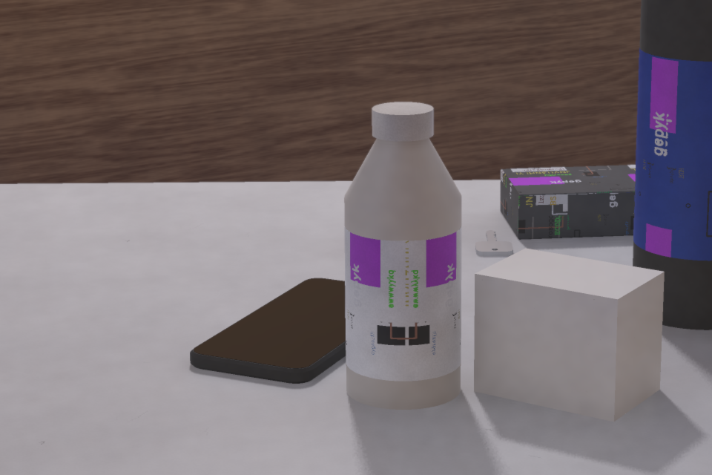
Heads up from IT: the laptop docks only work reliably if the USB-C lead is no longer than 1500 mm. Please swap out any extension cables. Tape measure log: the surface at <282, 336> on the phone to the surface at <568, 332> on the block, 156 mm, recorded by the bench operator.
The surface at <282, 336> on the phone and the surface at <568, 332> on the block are 156 mm apart.
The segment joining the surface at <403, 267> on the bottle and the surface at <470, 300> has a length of 174 mm.
